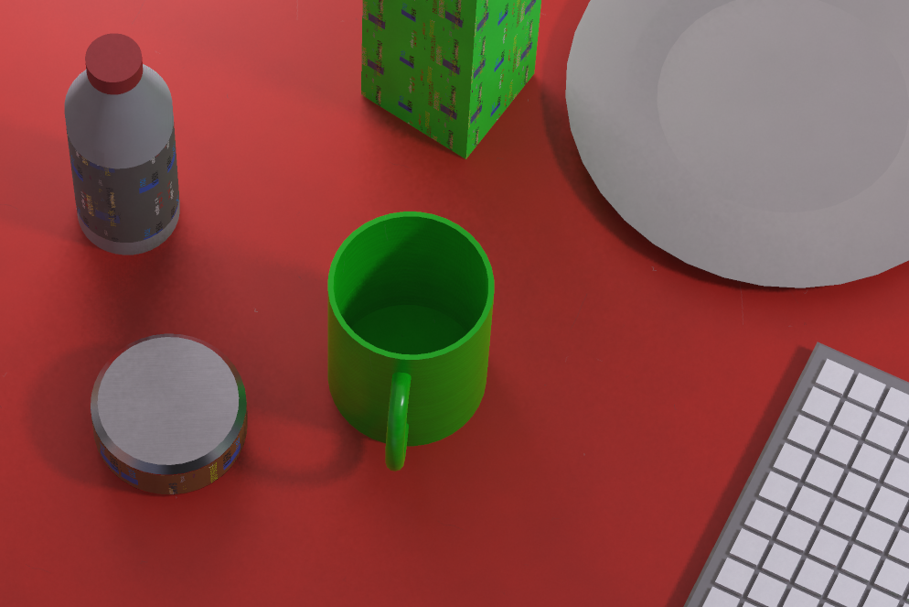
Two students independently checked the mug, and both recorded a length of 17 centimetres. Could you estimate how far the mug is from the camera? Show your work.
Real size: about 17.0 cm (from the question)
Opposite edges: (410, 211), (410, 445)
Size in pixels = 445 - 211 = 234 px
Focal length: about 3790 px
Distance from the camera = focal length * real size / size in pixels = 3790 * 17.0 / 234 = 275.3 cm
